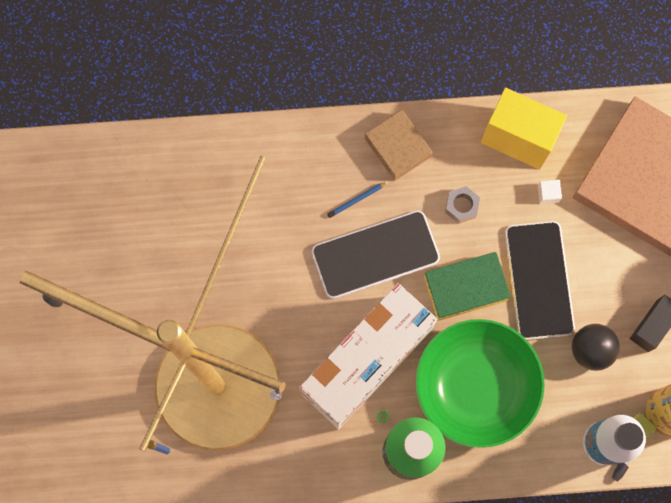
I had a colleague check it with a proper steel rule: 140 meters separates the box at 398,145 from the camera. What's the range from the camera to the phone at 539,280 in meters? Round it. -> 1.6 meters
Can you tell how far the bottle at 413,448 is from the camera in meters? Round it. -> 1.4 meters
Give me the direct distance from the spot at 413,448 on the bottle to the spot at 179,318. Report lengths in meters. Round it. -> 0.4 meters
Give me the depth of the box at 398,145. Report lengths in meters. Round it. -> About 1.6 meters, going by the photo. Is 140 meters a typo?
